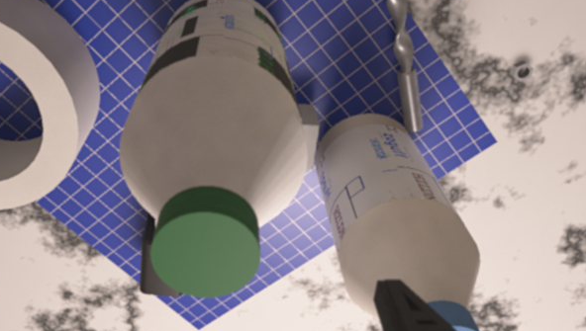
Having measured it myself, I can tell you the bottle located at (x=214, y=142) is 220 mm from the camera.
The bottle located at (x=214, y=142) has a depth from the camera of 220 mm.
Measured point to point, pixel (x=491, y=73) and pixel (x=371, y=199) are 169 mm apart.
